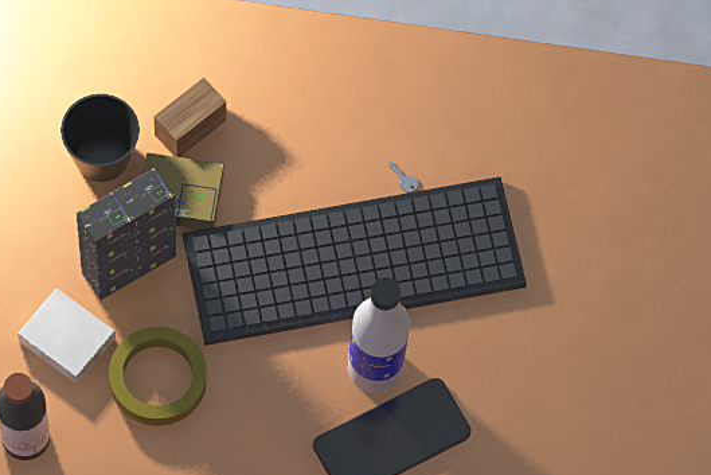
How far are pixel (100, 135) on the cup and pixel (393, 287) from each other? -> 0.5 meters.
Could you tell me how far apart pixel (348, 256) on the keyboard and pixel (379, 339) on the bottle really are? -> 0.2 meters.
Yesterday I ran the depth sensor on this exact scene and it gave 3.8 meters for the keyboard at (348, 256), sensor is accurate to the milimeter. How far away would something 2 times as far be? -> 7.6 meters.
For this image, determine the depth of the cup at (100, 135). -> 3.9 meters.
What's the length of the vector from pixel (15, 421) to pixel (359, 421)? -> 0.4 meters.
